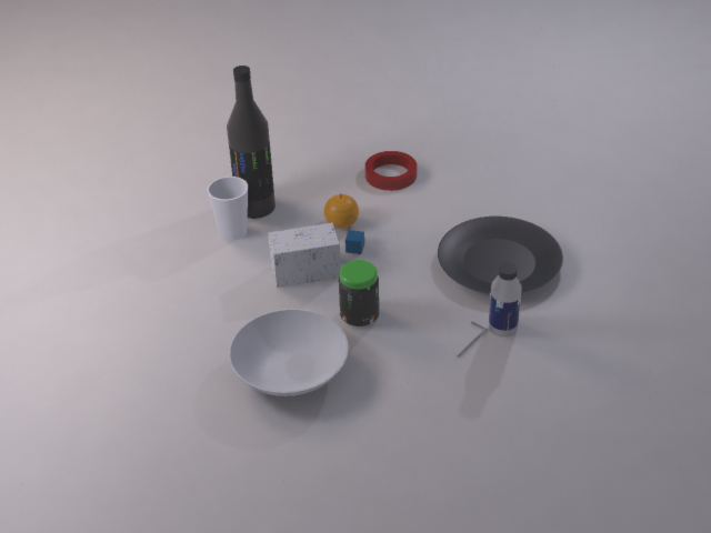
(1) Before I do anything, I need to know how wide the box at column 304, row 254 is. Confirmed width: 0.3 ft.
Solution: 0.3 ft
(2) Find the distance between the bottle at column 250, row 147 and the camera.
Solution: 4.9 ft
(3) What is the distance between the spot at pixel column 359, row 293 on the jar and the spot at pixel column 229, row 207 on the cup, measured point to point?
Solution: 0.8 ft
